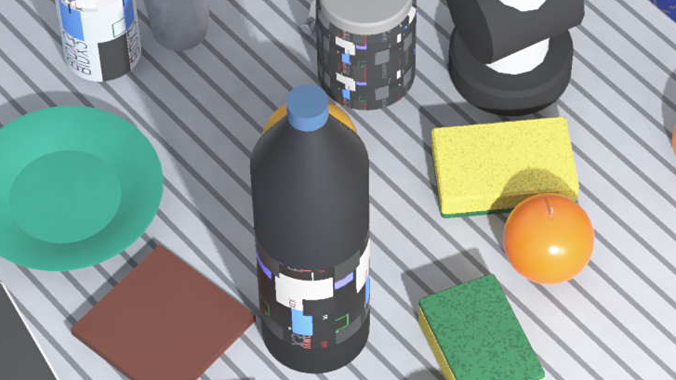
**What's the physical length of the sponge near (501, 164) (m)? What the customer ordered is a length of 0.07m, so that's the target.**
0.12m

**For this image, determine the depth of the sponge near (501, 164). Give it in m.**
2.14m

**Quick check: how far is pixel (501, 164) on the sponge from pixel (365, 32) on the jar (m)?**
0.16m

